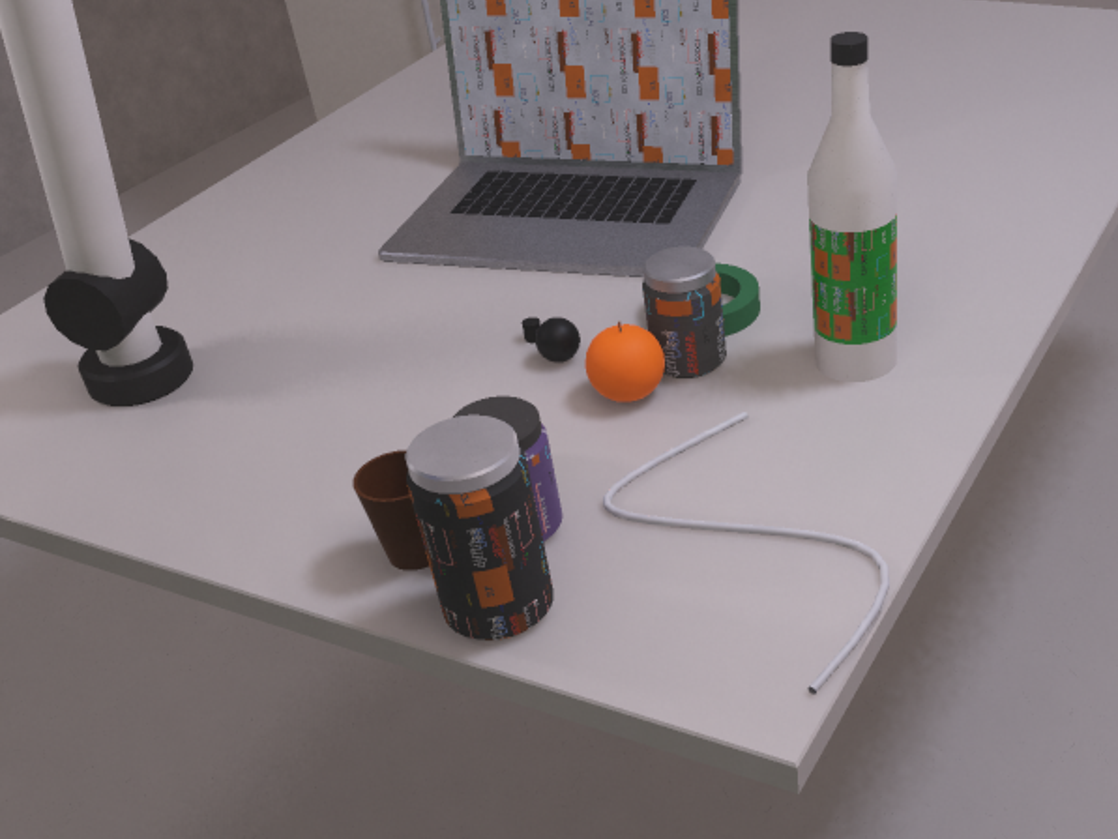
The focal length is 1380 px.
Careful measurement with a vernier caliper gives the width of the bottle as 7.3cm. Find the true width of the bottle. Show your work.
Actual size = 7.3 cm (your figure)
So the width is 7.3 cm.
